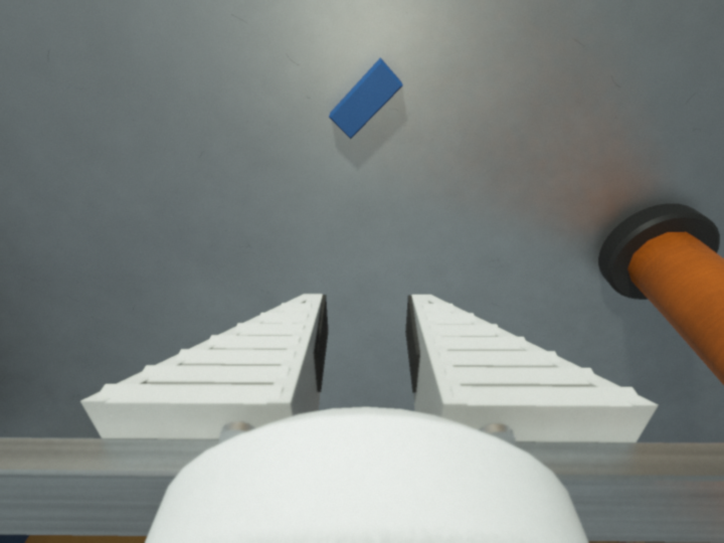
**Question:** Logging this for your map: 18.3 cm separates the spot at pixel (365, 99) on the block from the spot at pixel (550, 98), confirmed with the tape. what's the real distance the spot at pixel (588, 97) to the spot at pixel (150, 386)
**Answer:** It comes to 45.4 cm.

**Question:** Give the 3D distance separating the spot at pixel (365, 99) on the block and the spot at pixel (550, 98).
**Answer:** It comes to 18.3 cm.

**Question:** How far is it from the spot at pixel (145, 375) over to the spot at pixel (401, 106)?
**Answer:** Straight line: 37.8 cm.

